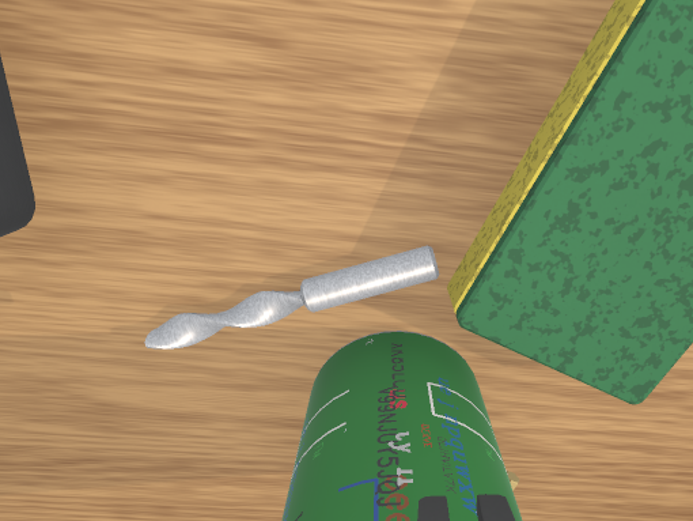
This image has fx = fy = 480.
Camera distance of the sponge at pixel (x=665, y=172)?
12.2 cm

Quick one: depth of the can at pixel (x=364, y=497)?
10.1 cm

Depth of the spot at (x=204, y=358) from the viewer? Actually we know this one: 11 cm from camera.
11 cm

